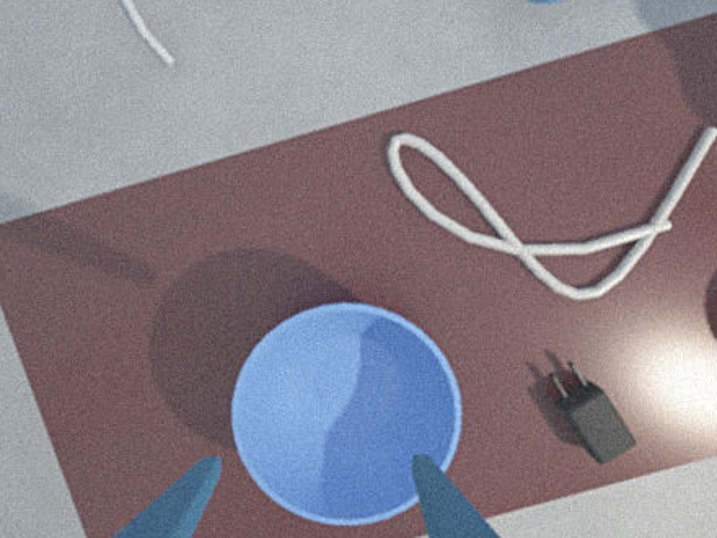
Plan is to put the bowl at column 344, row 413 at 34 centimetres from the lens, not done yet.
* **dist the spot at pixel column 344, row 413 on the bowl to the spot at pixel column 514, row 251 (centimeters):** 14
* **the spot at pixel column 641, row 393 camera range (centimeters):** 29
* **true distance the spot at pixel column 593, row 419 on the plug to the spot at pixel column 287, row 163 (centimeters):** 22
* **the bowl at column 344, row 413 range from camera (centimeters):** 29
